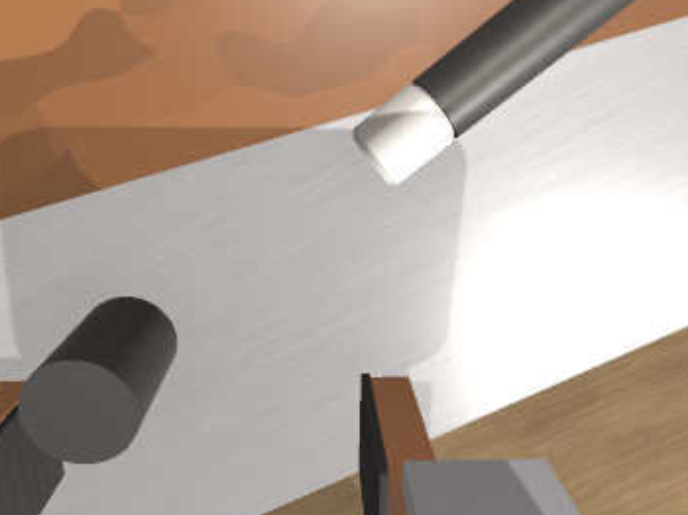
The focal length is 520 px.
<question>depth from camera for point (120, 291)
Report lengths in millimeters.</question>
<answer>I'd say 88 millimeters.</answer>
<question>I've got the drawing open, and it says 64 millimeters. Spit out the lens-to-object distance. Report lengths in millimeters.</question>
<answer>It's 64 millimeters away.</answer>
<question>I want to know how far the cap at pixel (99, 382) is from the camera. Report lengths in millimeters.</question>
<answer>It's 51 millimeters away.</answer>
